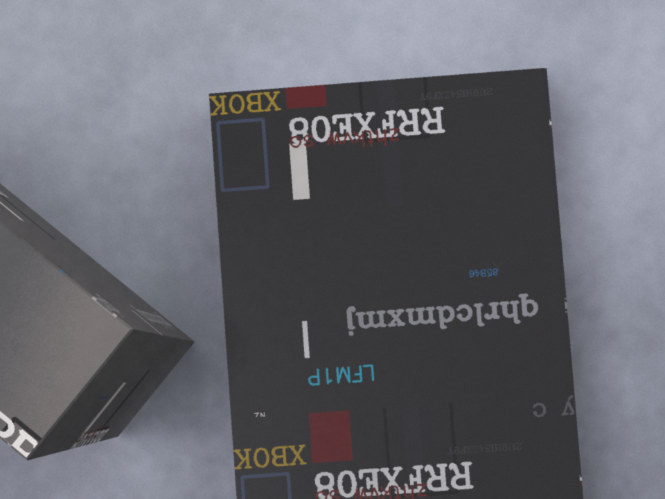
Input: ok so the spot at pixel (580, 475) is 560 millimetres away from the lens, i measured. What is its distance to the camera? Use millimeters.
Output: 560 millimetres.
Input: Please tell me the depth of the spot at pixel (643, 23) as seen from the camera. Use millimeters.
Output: 597 millimetres.
